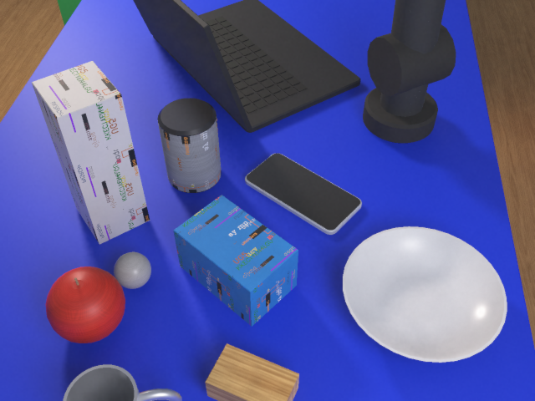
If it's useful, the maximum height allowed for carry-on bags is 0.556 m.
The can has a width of 0.071 m.
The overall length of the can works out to 0.125 m.
